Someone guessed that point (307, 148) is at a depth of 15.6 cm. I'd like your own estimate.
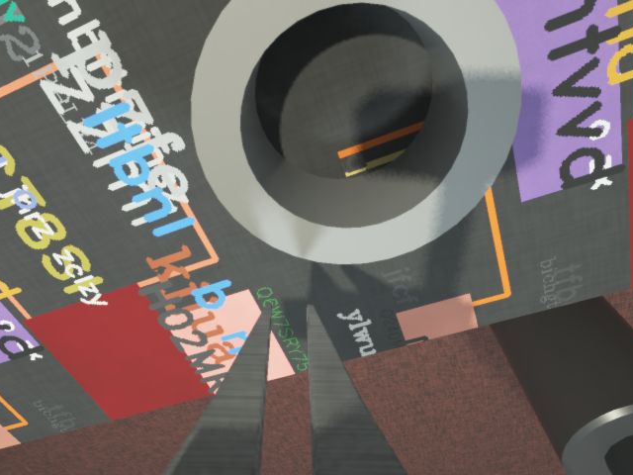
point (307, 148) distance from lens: 20.2 cm
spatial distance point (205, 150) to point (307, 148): 6.2 cm
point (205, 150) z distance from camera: 15.2 cm
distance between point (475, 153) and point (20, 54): 18.8 cm
